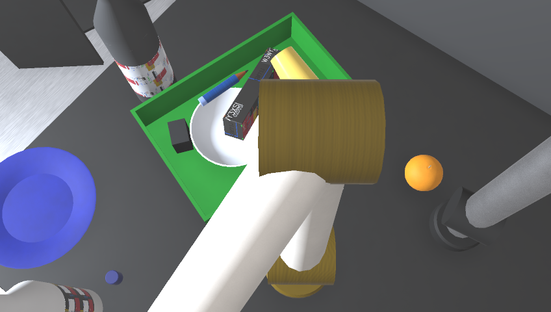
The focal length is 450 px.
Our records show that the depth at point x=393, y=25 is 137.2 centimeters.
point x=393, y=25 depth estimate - 137.2 centimeters
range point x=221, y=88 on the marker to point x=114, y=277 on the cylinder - 54.1 centimeters
